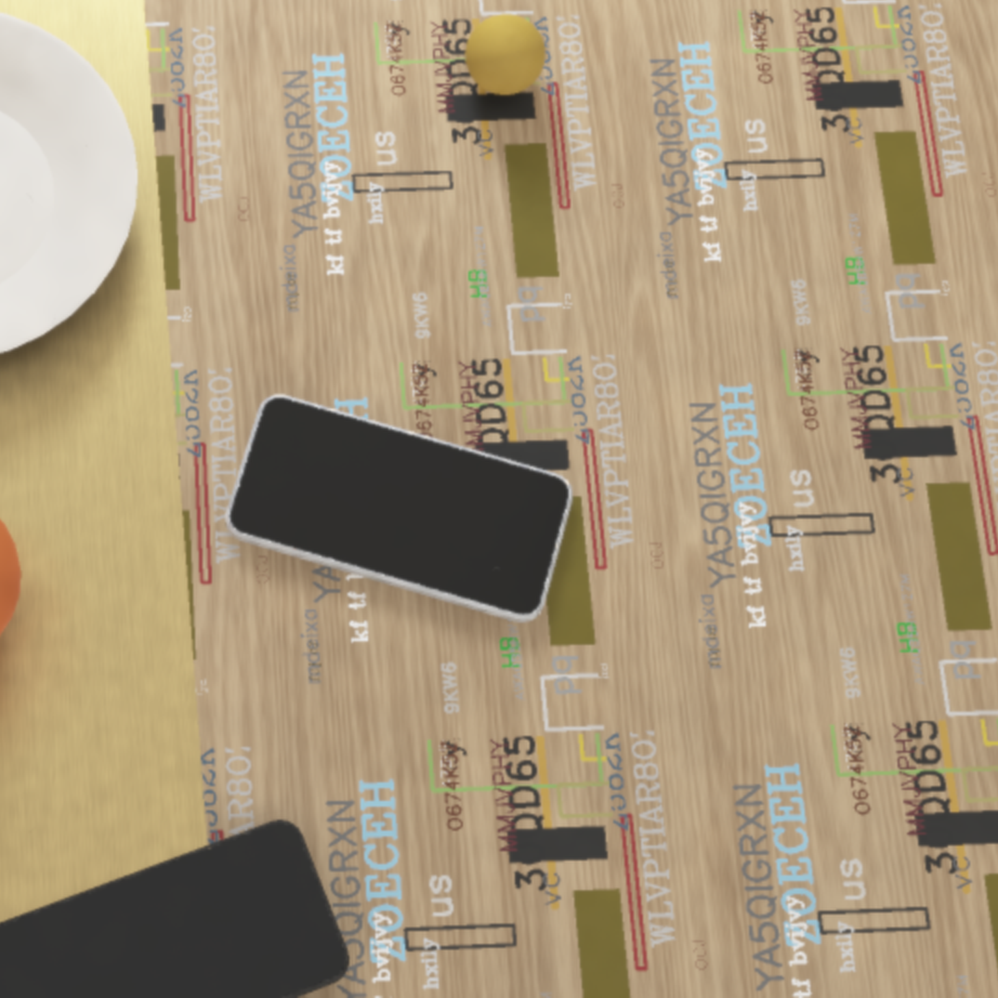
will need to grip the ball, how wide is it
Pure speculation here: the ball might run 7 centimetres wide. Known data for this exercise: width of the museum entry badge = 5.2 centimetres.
3.9 centimetres
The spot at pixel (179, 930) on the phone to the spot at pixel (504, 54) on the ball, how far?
45.1 centimetres
